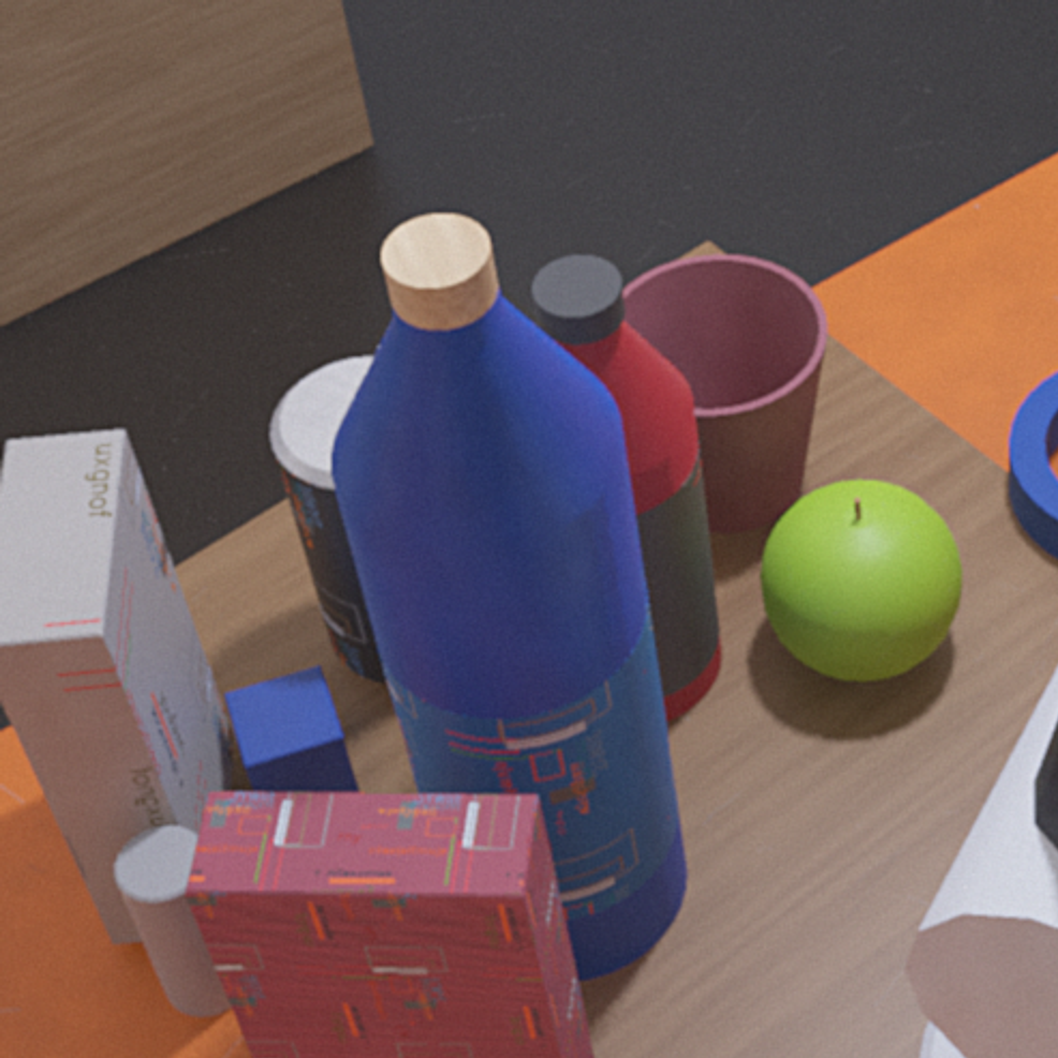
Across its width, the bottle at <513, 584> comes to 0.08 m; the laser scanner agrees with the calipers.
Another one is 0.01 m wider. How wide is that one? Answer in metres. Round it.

0.09 m

